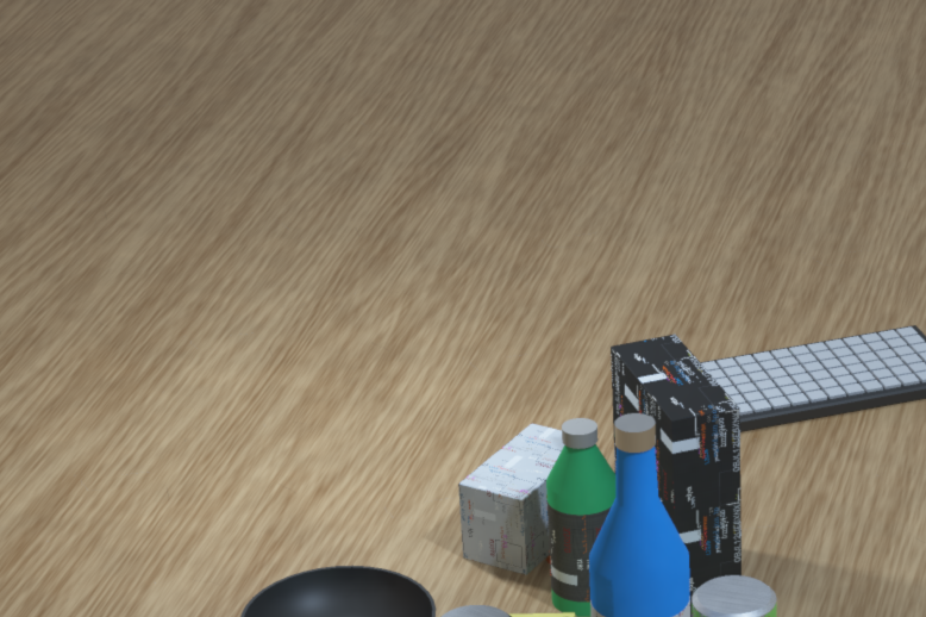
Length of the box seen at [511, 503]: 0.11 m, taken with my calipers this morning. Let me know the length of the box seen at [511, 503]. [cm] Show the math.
Actual size = 11.0 cm (as stated)
There's nothing to calculate: the length is 11.0 cm.
